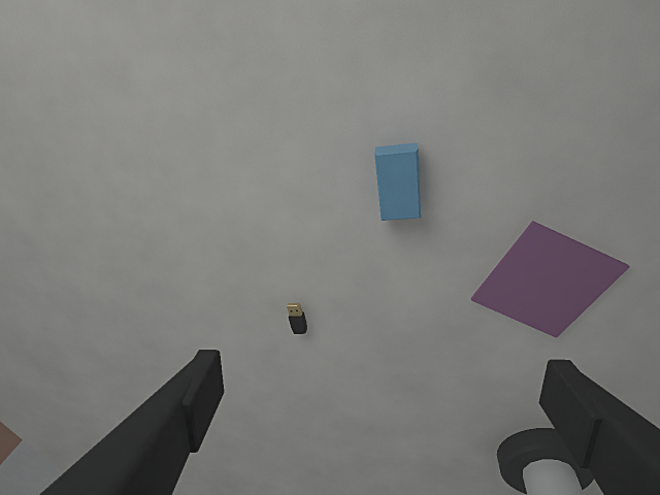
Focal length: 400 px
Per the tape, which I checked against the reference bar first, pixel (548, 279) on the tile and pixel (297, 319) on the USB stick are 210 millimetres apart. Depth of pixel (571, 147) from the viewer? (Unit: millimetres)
262 mm
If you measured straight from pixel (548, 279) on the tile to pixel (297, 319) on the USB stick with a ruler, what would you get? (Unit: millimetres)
210 mm
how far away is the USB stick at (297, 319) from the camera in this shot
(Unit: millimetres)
360 mm
